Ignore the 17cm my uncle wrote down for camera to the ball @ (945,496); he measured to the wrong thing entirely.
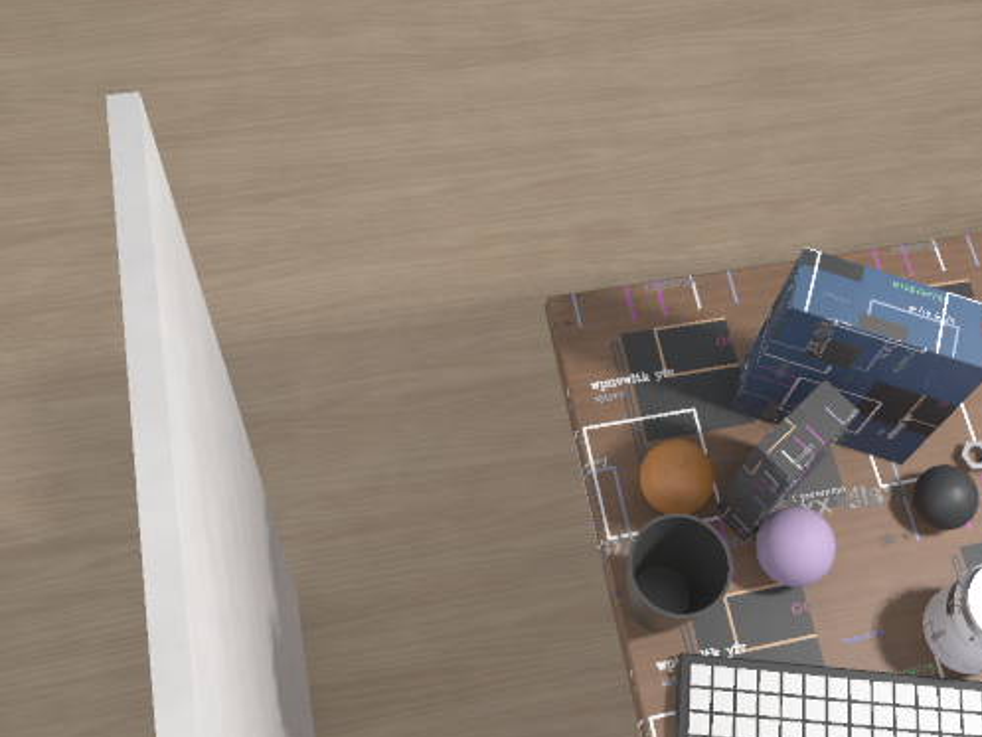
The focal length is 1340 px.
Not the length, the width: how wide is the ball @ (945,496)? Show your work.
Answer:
Distance ≈ 115.8 cm
Edge pixels: (913, 496), (979, 496)
Span in the image = 979 - 913 = 66 px
Actual span = distance × span in the image / focal length = 115.8 × 66 / 1340 = 5.7 cm
